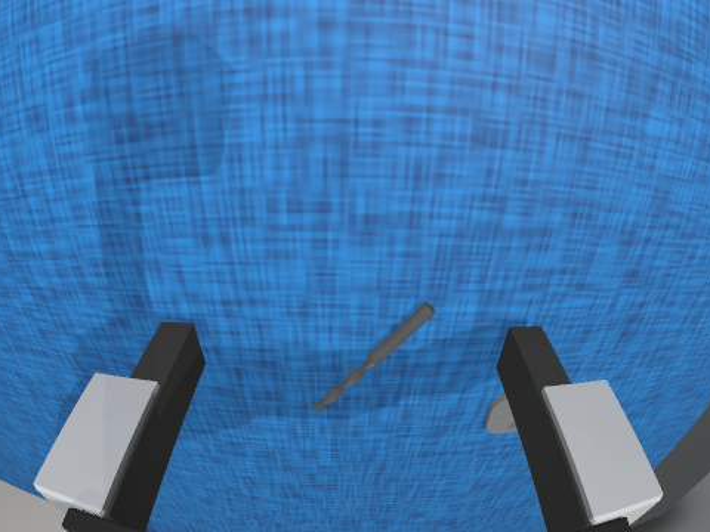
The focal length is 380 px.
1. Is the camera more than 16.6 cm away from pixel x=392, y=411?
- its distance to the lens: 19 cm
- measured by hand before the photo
Yes
